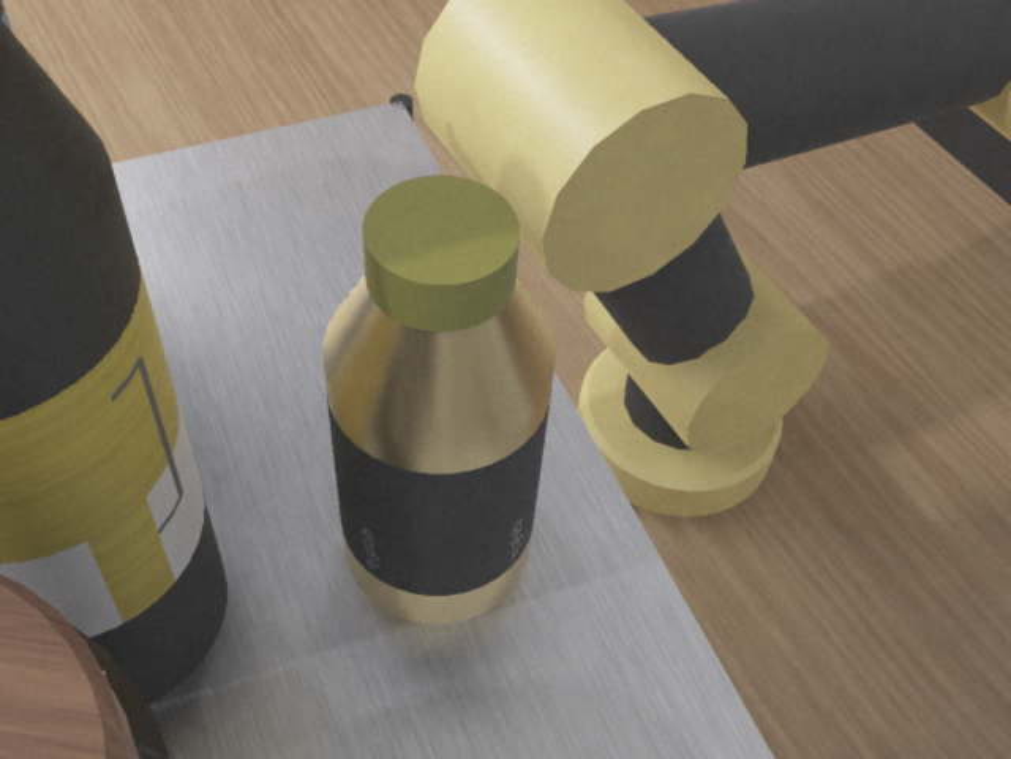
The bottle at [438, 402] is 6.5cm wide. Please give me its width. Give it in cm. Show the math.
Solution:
Actual span ~ 6.5 cm (from the question)
There's nothing to calculate: the width is 6.5 cm.
